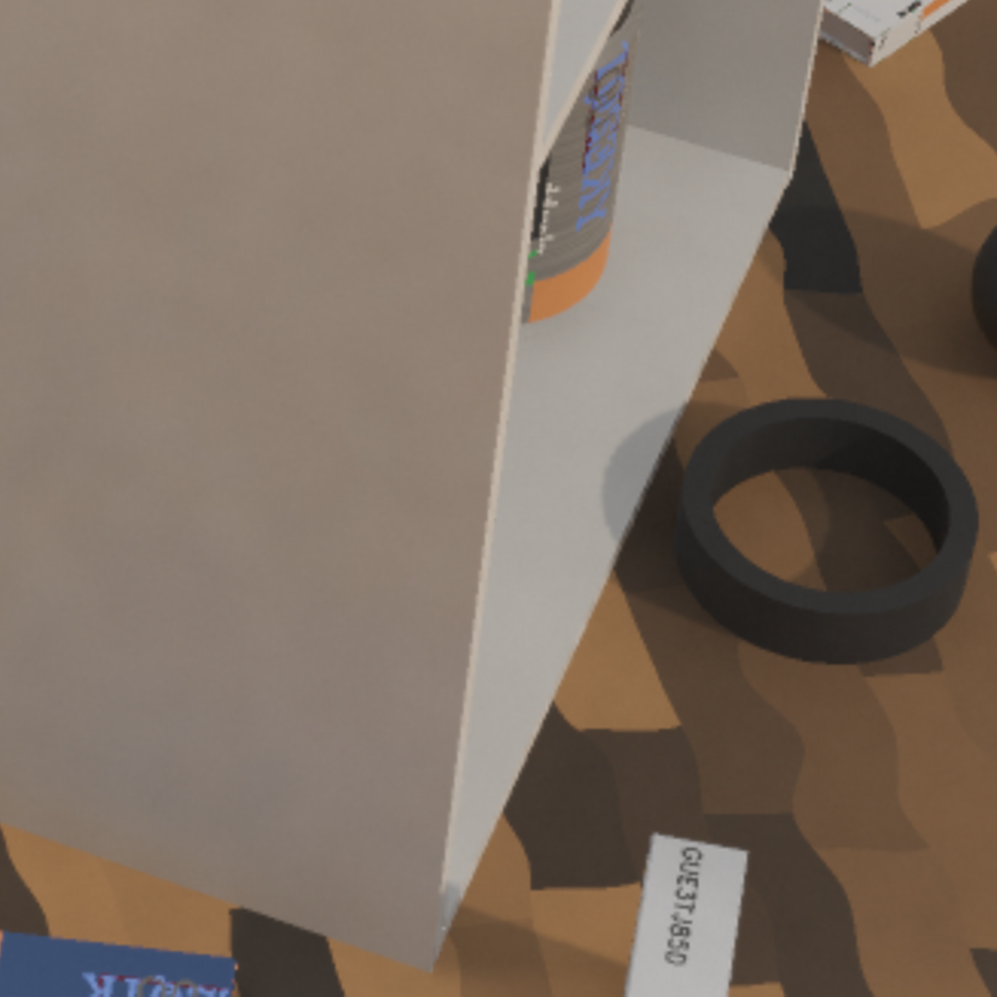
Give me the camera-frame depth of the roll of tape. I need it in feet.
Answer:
4.4
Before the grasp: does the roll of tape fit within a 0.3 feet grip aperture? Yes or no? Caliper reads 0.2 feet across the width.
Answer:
yes
